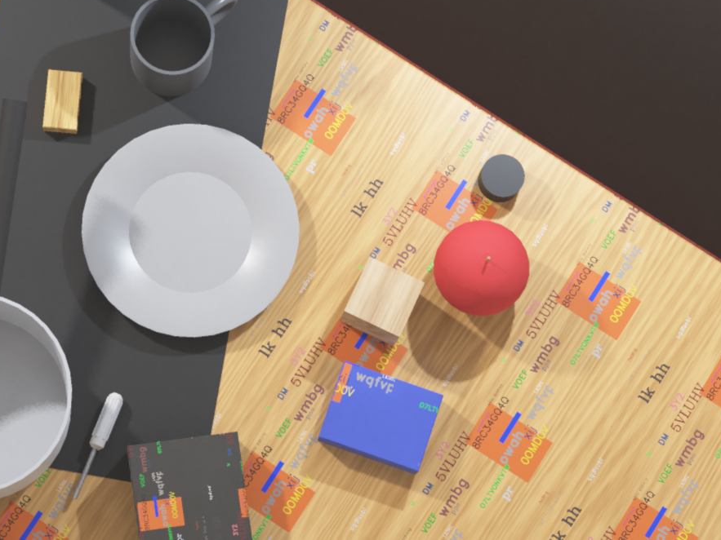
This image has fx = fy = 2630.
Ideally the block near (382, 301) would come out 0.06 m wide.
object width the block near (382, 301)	0.05 m
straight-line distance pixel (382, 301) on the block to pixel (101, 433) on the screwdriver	0.27 m
